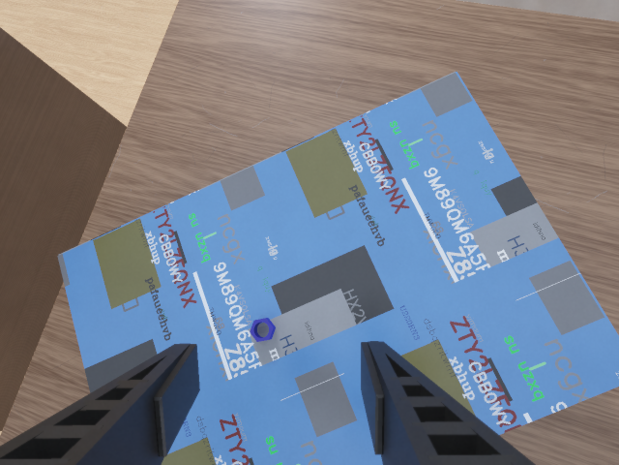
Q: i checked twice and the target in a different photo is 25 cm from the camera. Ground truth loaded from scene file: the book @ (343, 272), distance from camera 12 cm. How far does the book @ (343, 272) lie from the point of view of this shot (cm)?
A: It's 12 cm.
